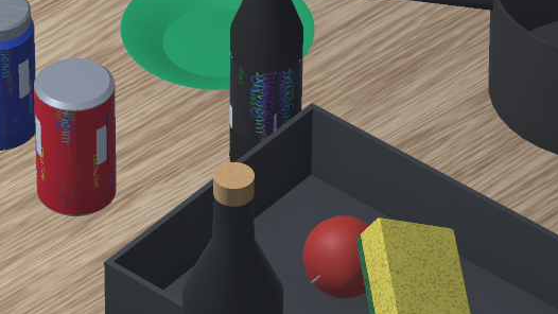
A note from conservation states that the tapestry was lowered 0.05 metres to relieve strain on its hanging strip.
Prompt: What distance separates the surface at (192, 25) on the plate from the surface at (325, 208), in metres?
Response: about 0.26 metres

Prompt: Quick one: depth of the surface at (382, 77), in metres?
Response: about 3.71 metres

